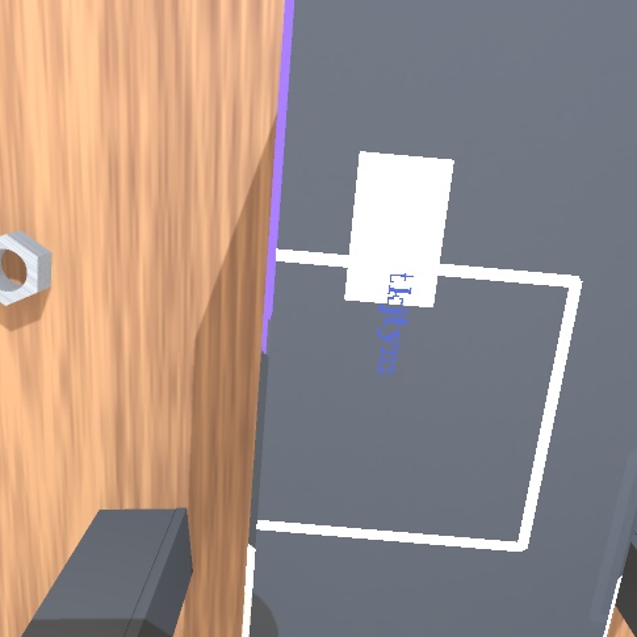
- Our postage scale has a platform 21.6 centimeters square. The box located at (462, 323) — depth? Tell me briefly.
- Close to 5.3 centimeters.
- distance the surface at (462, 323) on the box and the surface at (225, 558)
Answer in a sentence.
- That's roughly 7.7 centimeters.
